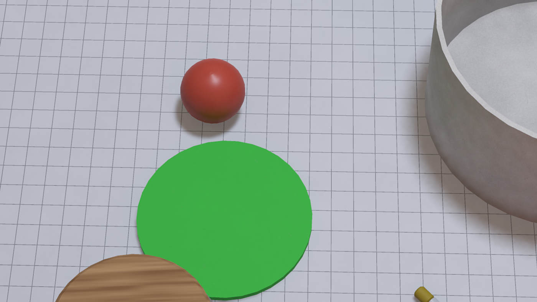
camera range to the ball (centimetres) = 80
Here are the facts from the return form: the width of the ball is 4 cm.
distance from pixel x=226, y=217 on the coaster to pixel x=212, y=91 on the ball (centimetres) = 8
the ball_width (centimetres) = 4
